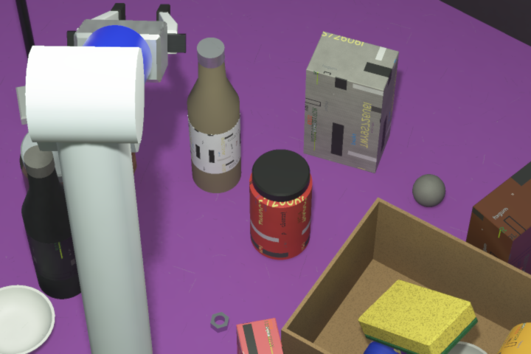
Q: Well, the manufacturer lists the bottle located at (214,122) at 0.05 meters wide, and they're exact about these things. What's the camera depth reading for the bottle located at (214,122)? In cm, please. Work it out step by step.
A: True size = 5.0 cm, as given
Opposite edges: (188, 116), (239, 114)
Apparent size = sqrt((239 - 188)**2 + (116 - 114)**2) = 51 px
Focal length ~ 1440 px
Depth = focal length * true size / apparent size = 1440 * 5.0 / 51 = 141.2 cm
